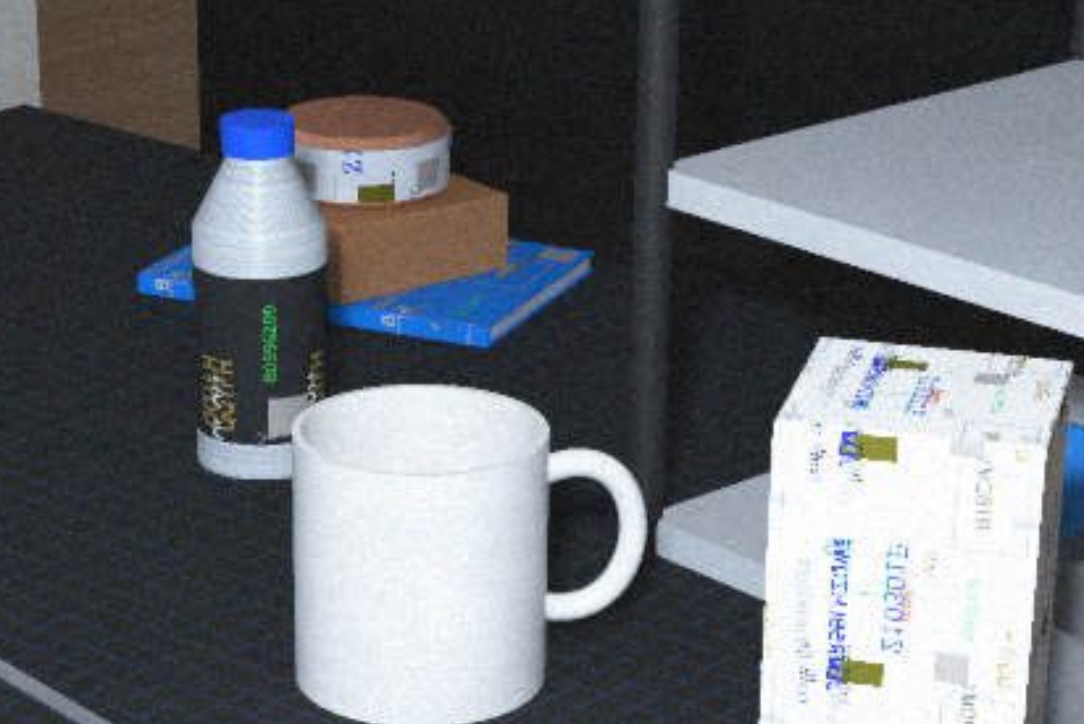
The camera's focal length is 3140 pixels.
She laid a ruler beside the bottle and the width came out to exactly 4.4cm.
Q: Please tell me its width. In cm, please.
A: 4.4cm
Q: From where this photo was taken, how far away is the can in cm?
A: 118.8cm
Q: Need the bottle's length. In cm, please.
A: 12.2cm
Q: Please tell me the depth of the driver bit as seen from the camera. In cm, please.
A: 88.2cm
